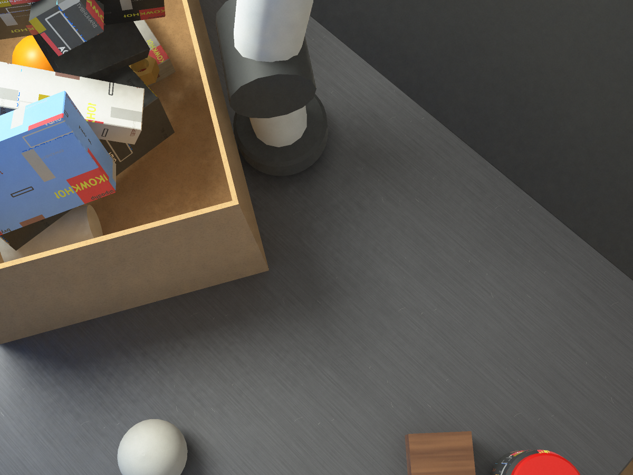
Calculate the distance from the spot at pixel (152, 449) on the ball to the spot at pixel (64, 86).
34 cm
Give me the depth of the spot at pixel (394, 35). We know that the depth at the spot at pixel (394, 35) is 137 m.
137 m can't be right. It looks like about 137 cm.
